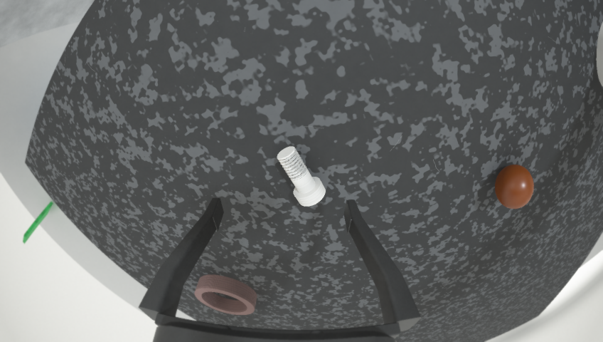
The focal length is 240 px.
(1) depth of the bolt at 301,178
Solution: around 0.184 m
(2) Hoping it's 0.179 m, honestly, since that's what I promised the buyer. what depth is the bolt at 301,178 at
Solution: around 0.184 m
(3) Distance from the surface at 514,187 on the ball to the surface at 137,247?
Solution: around 0.488 m
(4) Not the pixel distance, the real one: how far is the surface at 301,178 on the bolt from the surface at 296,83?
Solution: around 0.07 m
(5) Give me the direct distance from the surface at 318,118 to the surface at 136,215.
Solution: around 0.264 m
